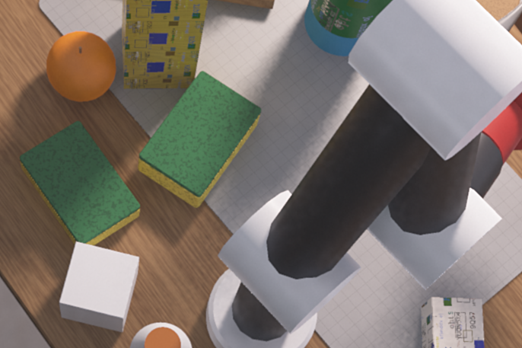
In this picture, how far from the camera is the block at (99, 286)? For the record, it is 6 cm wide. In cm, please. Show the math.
Physical span: about 6.0 cm (your figure)
Endpoints: (66, 278), (131, 295)
Apparent span = sqrt((131 - 66)^2 + (295 - 278)^2) = 67 px
Focal length: about 1190 px
Distance from the camera = focal length * physical span / apparent span = 1190 * 6.0 / 67 = 106.6 cm
